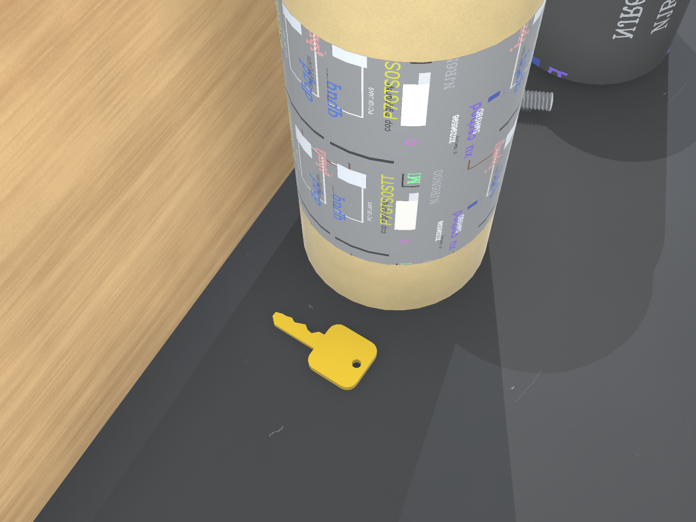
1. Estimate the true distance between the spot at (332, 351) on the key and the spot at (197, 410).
Roughly 6 centimetres in a straight line.
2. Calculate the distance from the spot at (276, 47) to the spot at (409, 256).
Roughly 10 centimetres in a straight line.
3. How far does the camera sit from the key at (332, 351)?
The depth is 36 centimetres.
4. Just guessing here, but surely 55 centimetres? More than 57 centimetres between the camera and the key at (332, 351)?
No
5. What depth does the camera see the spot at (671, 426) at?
I'd estimate 34 centimetres.
